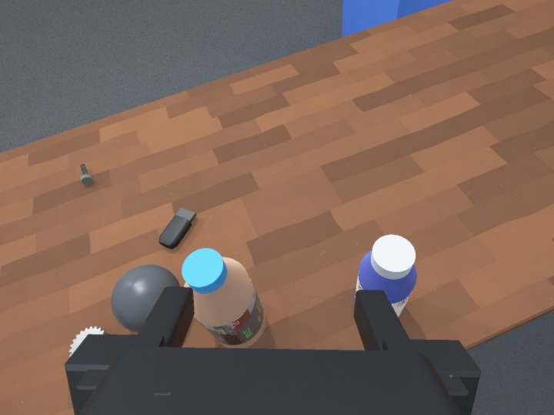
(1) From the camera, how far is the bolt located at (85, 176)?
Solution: 47.9cm
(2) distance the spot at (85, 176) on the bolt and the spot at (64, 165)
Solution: 6.6cm
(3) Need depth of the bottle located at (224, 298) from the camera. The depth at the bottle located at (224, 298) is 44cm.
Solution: 44cm
